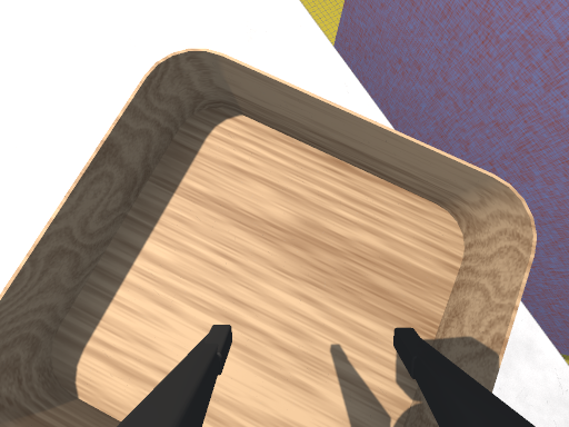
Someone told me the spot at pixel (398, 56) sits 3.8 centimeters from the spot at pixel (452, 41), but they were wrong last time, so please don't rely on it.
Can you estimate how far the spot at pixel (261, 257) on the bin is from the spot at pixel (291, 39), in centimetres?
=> 24.8 centimeters
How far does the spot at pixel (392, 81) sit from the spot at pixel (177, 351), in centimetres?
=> 76.6 centimeters
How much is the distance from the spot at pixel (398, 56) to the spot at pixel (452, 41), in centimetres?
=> 15.7 centimeters
